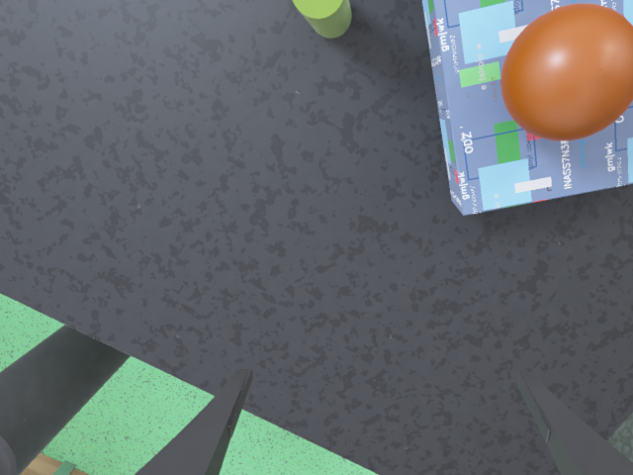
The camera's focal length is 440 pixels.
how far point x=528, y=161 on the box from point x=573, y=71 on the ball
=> roughly 8.2 cm
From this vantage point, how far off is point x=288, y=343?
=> Close to 37.9 cm.
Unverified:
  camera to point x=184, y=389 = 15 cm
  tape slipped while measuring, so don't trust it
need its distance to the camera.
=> Looks like 120.5 cm.
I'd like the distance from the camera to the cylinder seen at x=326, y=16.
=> Roughly 22.9 cm.
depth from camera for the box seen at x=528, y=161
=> Roughly 26.6 cm from the viewpoint.
